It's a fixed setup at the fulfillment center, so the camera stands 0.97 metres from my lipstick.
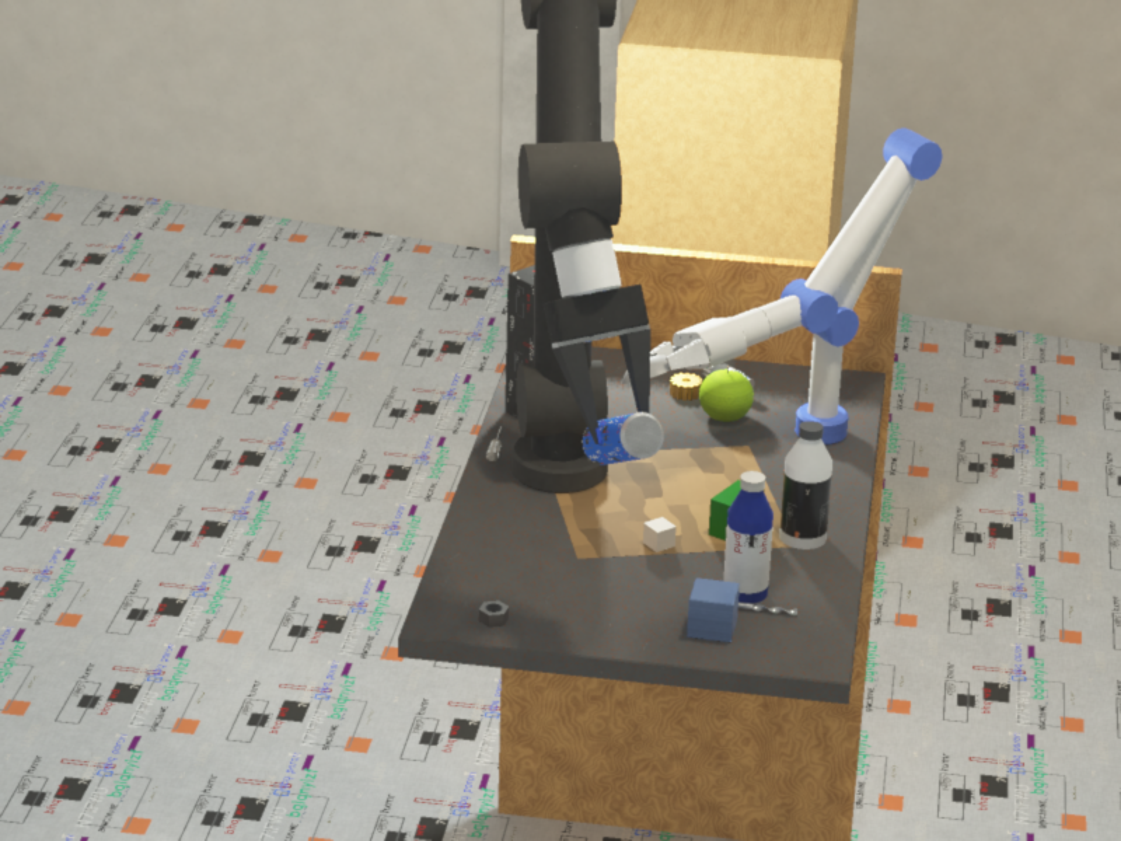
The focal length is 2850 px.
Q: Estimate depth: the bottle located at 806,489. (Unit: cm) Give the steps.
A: True span ≈ 6.0 cm
Edges: (783, 483), (830, 486)
Apparent span = √((830 - 783)² + (486 - 483)²) = 47 px
Depth = focal length · true span / apparent span = 2850 · 6.0 / 47 = 363.8 cm
